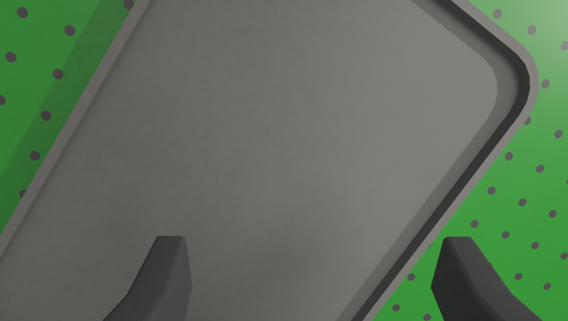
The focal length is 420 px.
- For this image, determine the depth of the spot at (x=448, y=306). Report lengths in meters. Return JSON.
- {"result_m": 0.11}
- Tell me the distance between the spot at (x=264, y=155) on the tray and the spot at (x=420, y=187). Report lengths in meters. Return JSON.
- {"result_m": 0.08}
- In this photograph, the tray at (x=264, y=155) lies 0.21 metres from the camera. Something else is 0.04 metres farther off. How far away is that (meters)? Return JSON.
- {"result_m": 0.25}
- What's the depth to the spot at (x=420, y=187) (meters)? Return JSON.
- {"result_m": 0.22}
